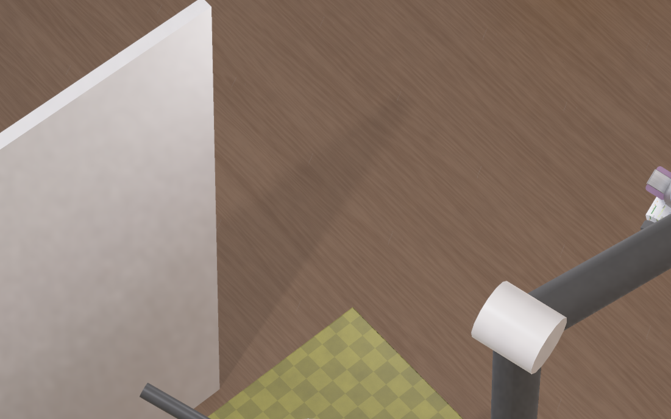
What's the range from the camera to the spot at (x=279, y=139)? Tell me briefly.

Roughly 14.4 ft from the viewpoint.

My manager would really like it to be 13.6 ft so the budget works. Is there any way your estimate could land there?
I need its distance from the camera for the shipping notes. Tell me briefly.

14.4 ft from the camera.

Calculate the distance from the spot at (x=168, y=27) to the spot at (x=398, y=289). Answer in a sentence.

The distance is about 3.9 ft.

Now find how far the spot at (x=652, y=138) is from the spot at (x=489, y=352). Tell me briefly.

About 1.8 ft.

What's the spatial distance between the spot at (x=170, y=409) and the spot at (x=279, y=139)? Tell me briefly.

Around 4.3 ft.

